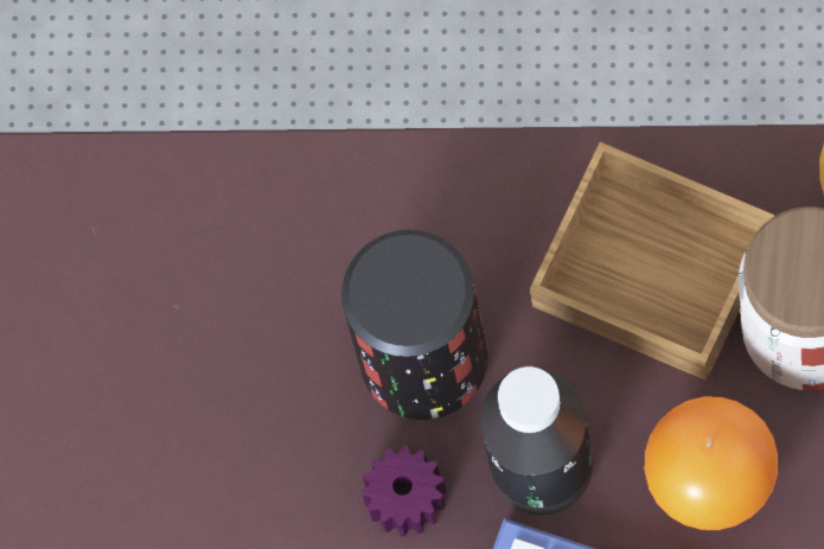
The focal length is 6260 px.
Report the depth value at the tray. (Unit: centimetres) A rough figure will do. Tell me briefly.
Somewhere near 324 centimetres.

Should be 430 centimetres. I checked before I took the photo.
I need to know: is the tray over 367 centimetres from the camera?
Yes

